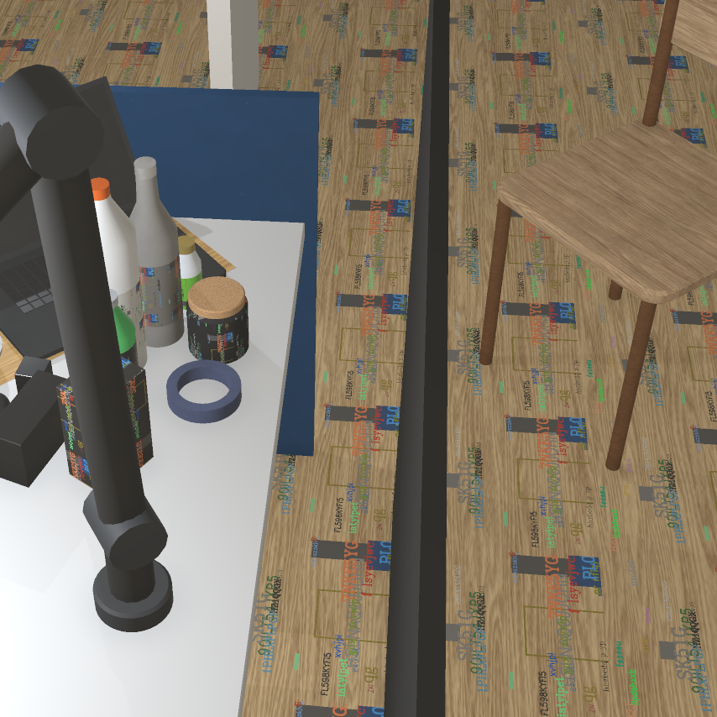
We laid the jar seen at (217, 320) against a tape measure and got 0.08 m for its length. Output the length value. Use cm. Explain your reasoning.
Physical span ≈ 8.0 cm (from the question)
No estimate is needed, so the answer is 8.0 cm.
